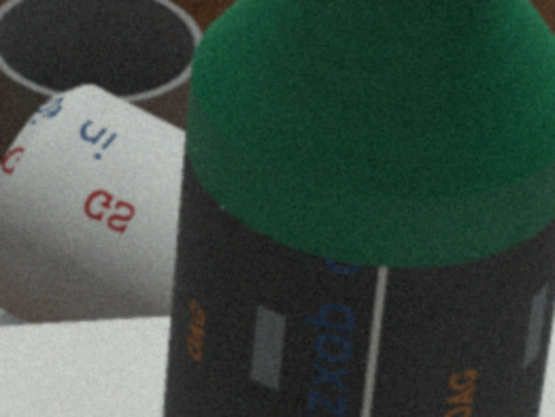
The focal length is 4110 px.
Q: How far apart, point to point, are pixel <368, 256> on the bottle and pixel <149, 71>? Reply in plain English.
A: About 79 centimetres, straight-line.
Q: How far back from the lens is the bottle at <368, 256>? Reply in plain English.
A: I'd estimate 63.8 centimetres.
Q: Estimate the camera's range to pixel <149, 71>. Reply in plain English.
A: I'd say 142.4 centimetres.
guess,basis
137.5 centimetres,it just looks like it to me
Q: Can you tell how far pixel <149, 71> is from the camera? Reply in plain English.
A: Roughly 142.4 centimetres from the viewpoint.
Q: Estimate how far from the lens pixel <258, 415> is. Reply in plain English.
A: The depth is 66.3 centimetres.
